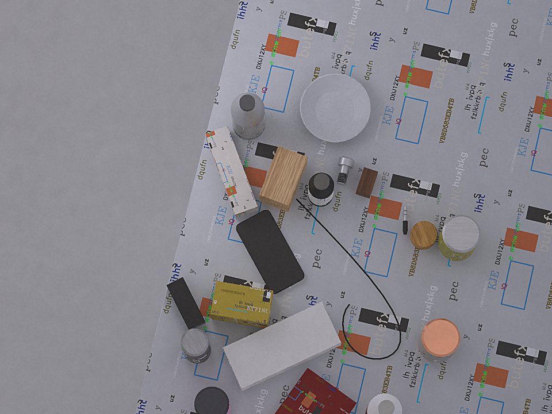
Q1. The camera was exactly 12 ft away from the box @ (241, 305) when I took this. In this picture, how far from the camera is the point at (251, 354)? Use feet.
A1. 12

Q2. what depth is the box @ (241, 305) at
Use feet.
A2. 12

